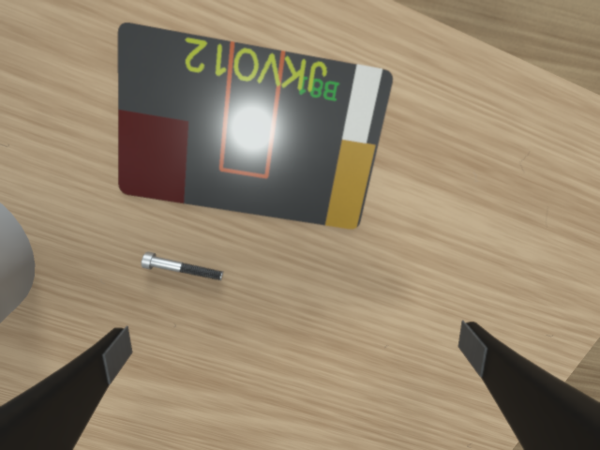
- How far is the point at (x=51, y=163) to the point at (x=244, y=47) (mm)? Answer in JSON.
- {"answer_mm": 77}
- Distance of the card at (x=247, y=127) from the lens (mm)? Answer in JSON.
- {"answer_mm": 113}
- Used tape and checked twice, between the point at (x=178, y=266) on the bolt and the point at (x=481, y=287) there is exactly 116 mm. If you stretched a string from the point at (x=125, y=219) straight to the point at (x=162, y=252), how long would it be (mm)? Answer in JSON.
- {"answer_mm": 18}
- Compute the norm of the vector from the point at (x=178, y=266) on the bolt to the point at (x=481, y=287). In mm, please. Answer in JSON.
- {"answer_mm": 116}
